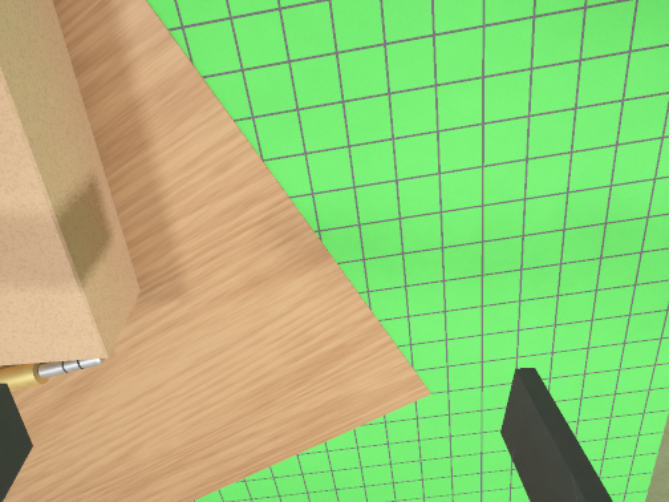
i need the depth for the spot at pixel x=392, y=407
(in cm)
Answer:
25.5 centimeters
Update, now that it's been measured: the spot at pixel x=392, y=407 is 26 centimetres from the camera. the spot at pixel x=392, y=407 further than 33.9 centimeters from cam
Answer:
no
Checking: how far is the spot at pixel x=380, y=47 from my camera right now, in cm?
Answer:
18 centimeters
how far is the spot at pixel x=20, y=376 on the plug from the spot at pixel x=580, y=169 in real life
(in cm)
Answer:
25 centimeters
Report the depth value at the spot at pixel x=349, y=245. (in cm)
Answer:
21.6 centimeters
